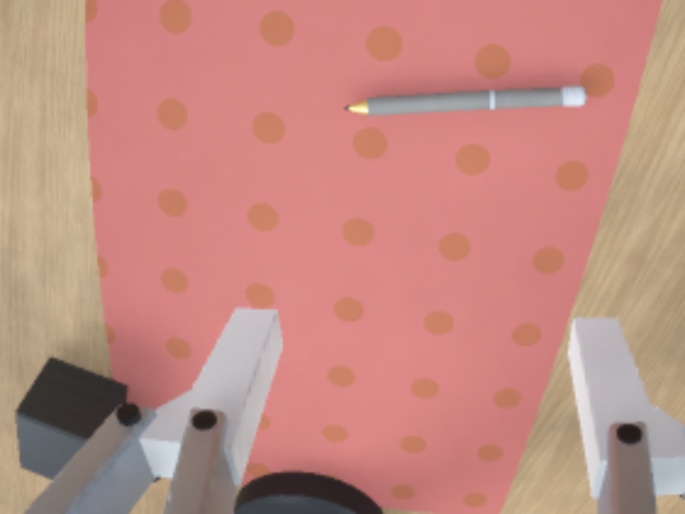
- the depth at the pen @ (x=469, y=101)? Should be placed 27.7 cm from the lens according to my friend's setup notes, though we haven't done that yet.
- 25.1 cm
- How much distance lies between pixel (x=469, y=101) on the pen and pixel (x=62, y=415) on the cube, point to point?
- 24.3 cm
